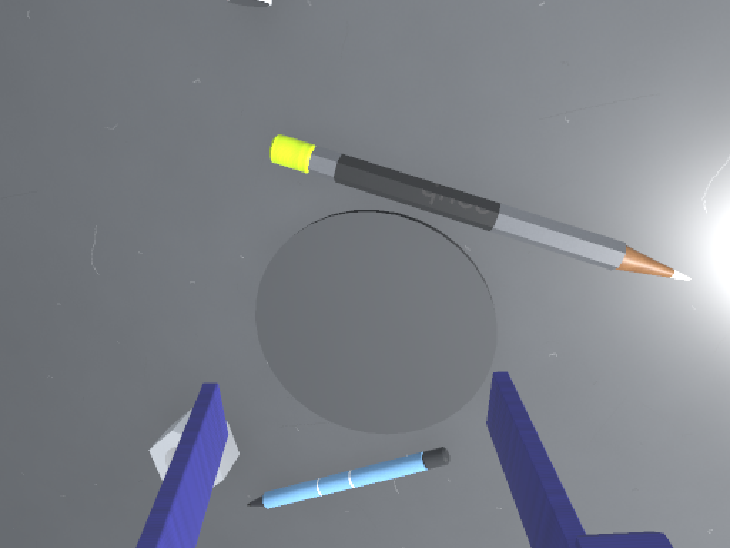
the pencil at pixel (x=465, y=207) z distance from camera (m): 0.16
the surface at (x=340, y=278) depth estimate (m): 0.18
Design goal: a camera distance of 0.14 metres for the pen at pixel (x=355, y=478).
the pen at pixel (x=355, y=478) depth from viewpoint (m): 0.21
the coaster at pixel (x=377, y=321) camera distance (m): 0.18
